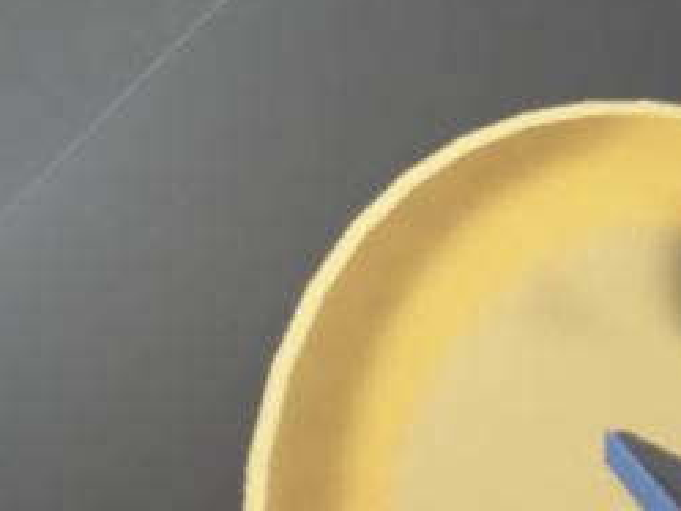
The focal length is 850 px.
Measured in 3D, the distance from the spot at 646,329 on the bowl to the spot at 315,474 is 97 millimeters.
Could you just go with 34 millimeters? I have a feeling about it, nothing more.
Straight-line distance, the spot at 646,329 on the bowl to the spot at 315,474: 97 millimeters.
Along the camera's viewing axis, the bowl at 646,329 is 217 millimeters out.
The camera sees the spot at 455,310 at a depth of 200 millimeters.
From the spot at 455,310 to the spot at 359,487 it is 46 millimeters.
